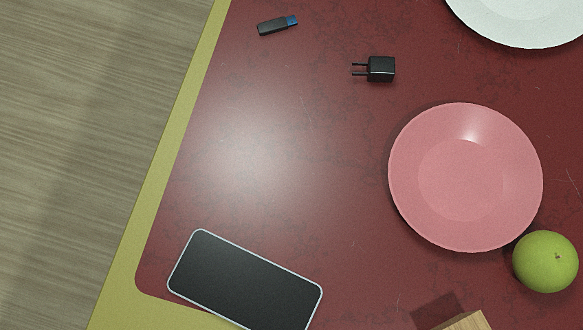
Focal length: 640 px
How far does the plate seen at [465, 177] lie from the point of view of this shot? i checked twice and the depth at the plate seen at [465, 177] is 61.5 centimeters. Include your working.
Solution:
Distance from the camera = 61.5 cm, as given
Answer: 61.5 cm
